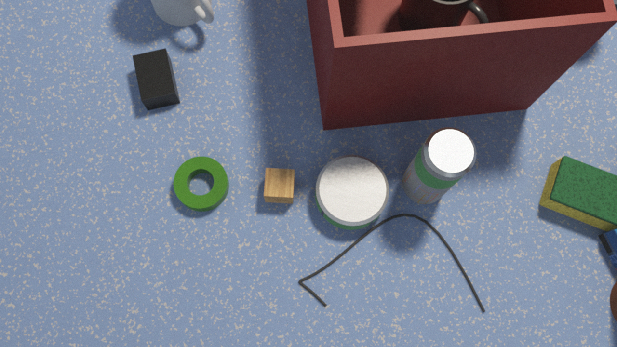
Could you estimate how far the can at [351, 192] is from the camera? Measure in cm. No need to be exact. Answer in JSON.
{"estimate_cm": 68}

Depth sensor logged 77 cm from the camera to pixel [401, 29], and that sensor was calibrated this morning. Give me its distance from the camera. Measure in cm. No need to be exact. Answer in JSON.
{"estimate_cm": 77}

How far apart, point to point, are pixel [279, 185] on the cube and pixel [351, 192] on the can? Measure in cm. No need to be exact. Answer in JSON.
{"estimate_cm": 8}

